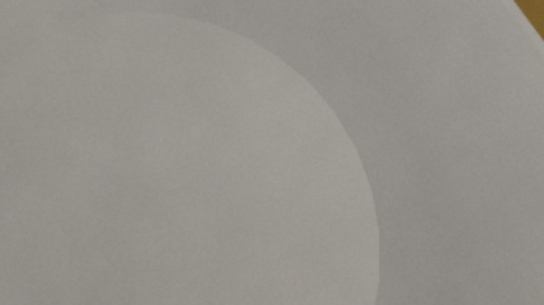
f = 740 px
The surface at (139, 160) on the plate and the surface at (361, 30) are 7 centimeters apart.
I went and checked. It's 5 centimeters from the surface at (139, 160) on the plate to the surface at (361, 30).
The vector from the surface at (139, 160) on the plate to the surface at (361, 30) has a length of 5 centimeters.
